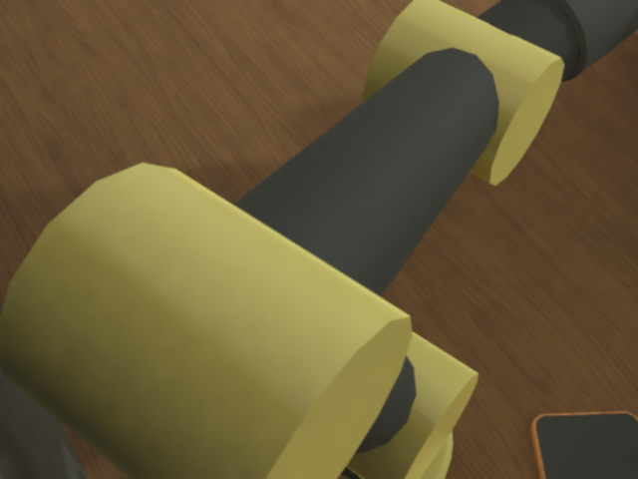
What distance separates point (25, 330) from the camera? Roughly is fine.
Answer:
23 centimetres
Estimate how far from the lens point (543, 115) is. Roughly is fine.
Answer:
53 centimetres
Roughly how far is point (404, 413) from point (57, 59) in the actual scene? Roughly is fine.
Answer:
52 centimetres
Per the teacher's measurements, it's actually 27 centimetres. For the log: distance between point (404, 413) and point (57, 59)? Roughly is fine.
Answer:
27 centimetres
